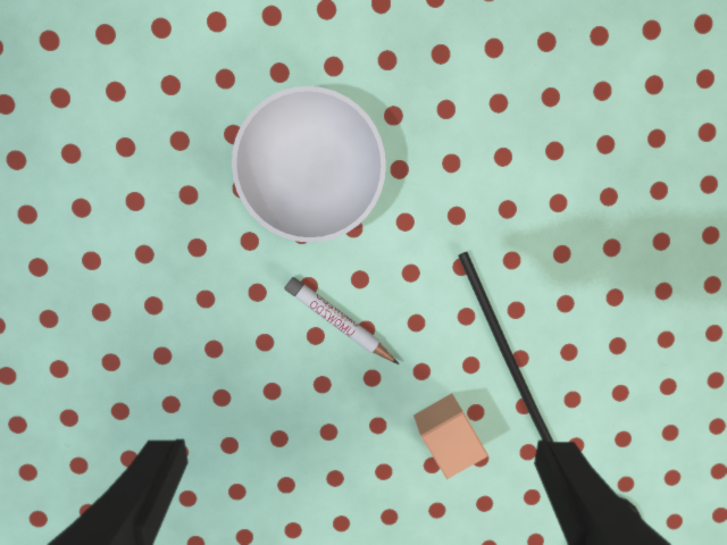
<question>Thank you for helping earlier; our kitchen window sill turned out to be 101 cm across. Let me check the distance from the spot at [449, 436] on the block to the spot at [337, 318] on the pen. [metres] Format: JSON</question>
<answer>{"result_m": 0.103}</answer>
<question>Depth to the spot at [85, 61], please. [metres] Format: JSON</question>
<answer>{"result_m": 0.321}</answer>
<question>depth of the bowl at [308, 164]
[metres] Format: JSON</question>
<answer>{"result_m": 0.331}</answer>
